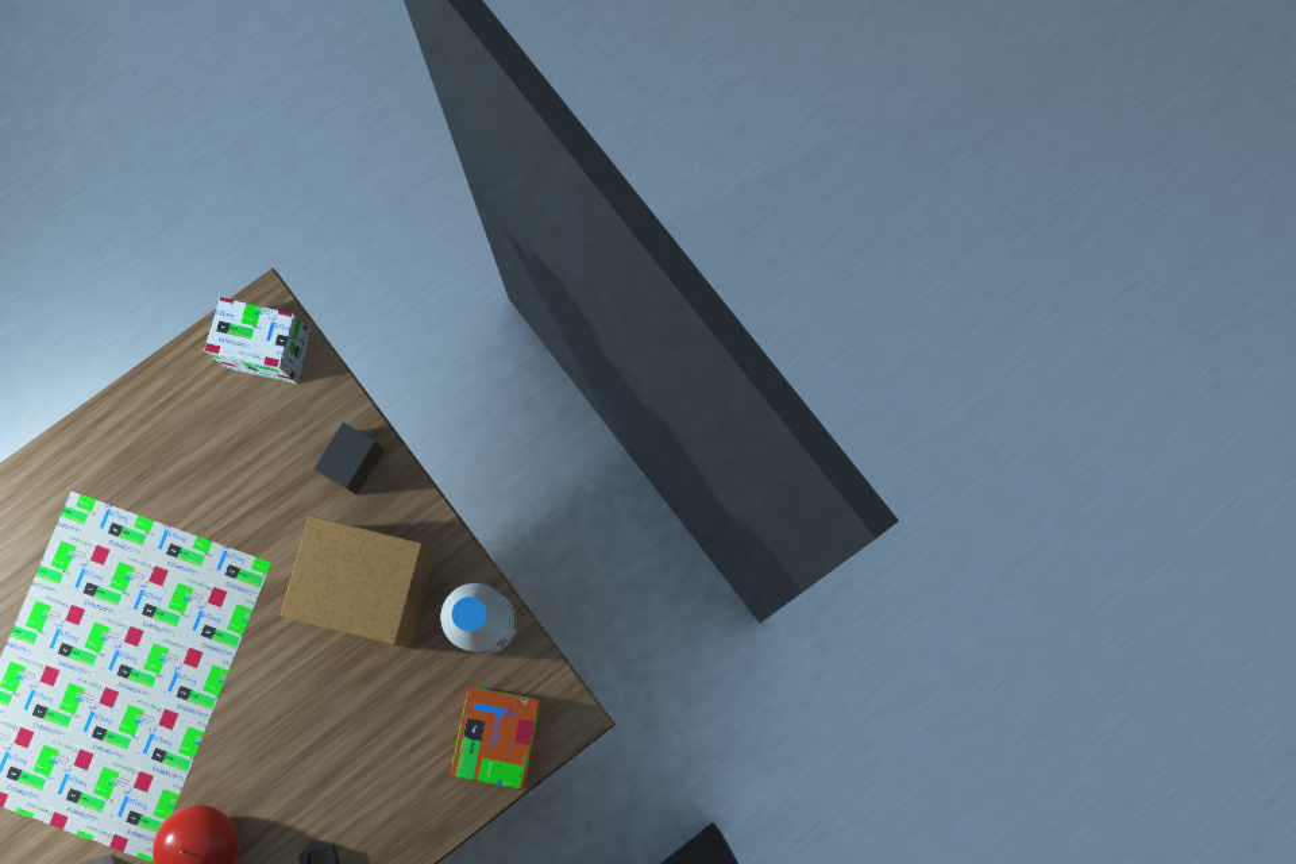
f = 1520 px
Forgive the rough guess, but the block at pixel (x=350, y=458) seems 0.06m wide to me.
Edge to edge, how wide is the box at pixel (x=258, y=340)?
approx. 0.06m
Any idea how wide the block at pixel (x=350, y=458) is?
approx. 0.05m
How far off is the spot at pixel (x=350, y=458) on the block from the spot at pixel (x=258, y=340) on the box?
approx. 0.14m
